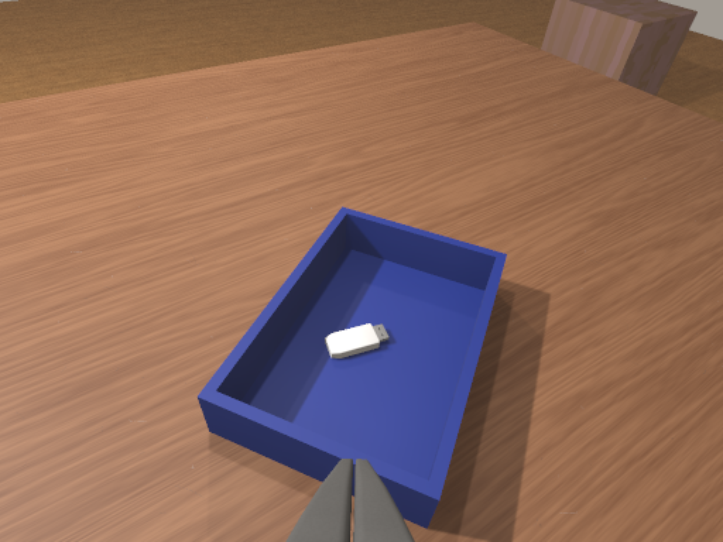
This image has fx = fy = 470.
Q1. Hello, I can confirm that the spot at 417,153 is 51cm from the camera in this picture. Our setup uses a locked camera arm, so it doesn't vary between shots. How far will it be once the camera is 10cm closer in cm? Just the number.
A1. 41

